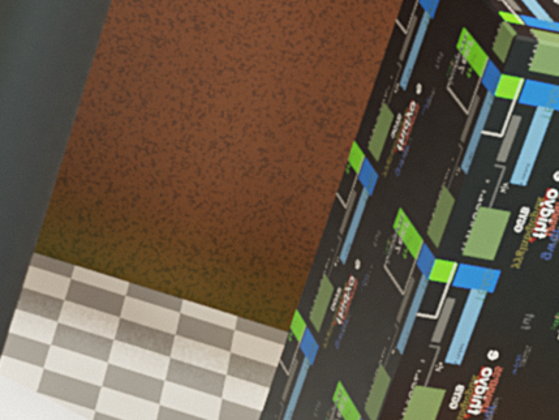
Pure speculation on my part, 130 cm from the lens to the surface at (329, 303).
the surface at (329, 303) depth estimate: 99 cm.
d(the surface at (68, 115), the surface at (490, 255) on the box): 41 cm.
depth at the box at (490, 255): 93 cm.
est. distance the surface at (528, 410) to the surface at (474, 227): 6 cm.
